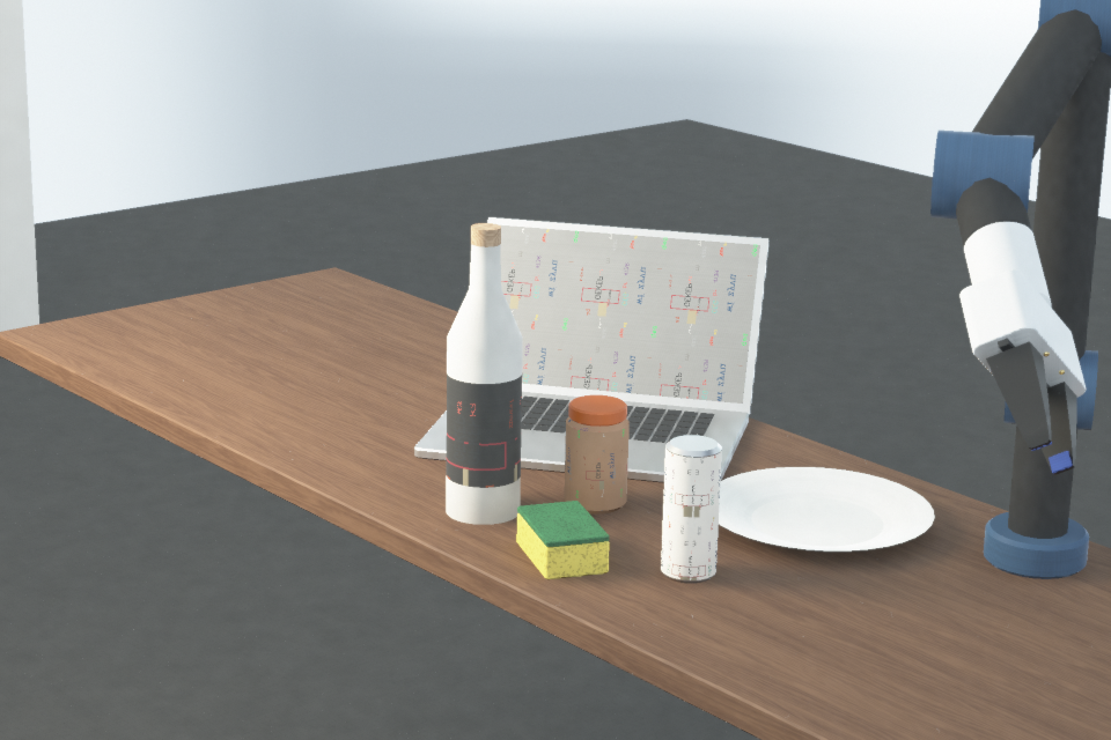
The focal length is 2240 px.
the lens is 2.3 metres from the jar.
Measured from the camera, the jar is 2.3 metres away.
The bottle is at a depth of 2.2 metres.
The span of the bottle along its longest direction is 0.3 metres.
